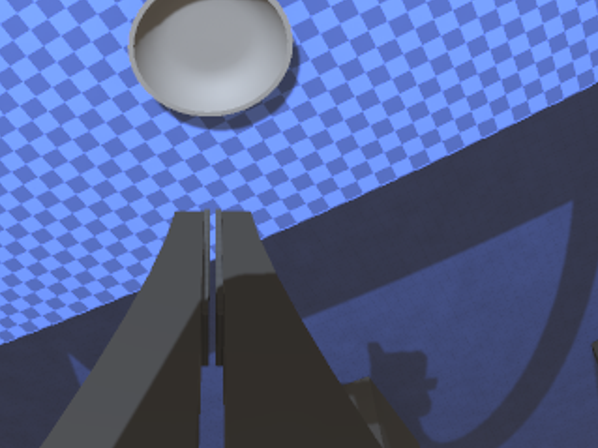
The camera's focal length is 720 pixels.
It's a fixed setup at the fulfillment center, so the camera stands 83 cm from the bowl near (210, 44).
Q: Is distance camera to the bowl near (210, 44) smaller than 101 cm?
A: Yes
